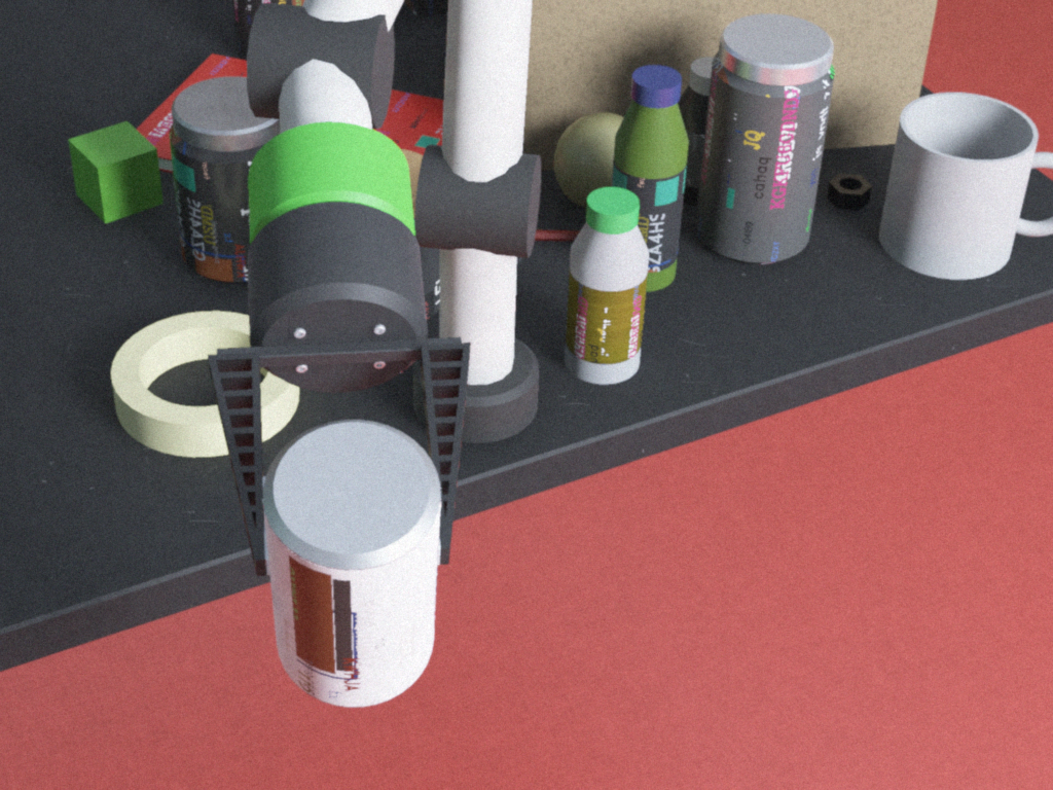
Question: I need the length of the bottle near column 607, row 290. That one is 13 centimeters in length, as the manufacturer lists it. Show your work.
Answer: Actual size ≈ 13.0 cm (from the question)
No estimate is needed, so the answer is 13.0 cm.
